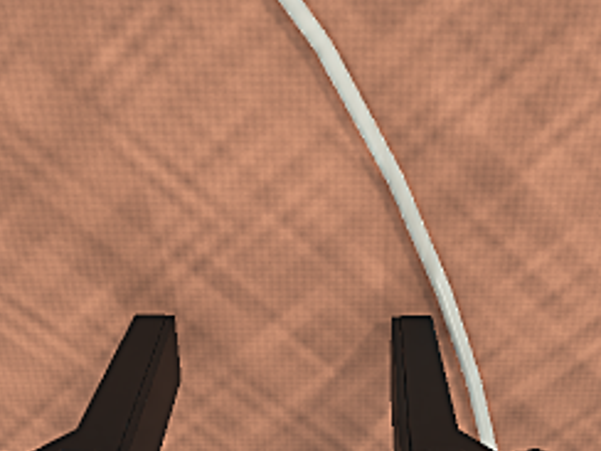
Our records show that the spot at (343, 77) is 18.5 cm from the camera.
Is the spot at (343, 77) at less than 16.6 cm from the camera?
No.

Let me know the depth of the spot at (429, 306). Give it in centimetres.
The depth is 22 cm.

